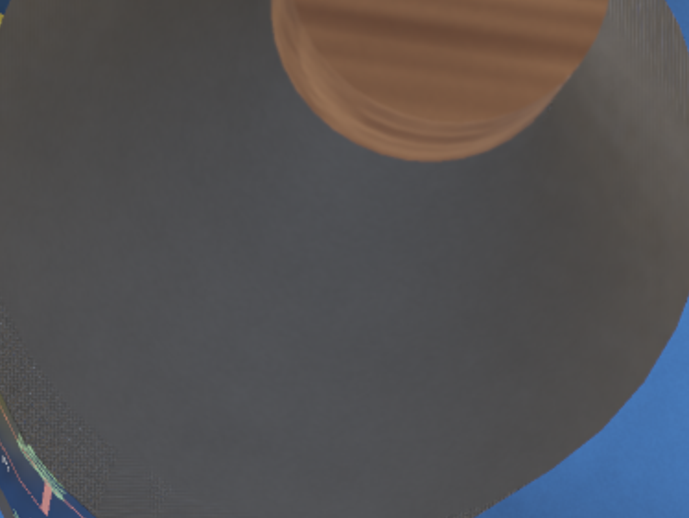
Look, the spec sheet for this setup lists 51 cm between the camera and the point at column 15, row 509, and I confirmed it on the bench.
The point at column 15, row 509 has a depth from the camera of 51 cm.
